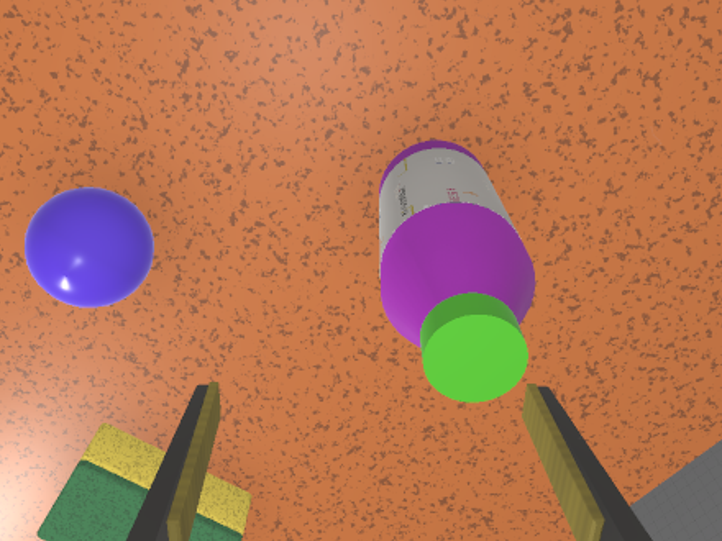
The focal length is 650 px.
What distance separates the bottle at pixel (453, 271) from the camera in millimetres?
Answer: Approximately 201 mm
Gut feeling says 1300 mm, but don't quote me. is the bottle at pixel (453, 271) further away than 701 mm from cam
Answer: No
